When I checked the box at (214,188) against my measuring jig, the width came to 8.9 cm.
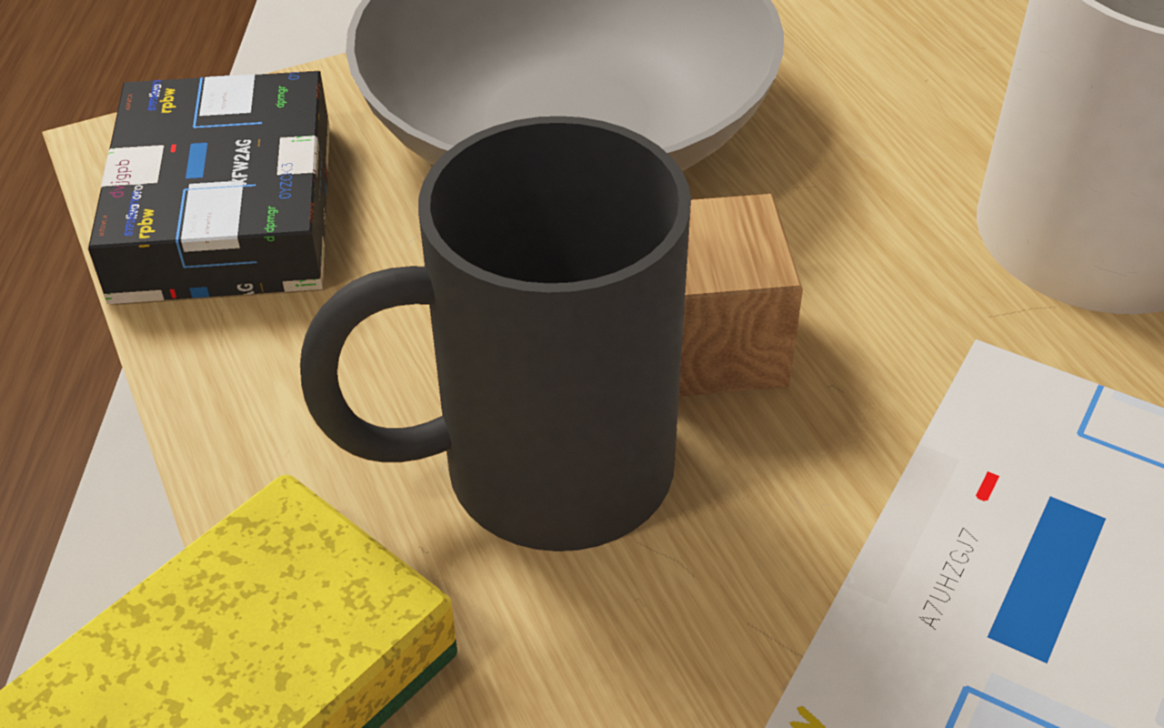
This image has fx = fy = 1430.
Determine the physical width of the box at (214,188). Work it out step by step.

True span = 8.9 cm (as stated)
No estimate is needed, so the answer is 8.9 cm.
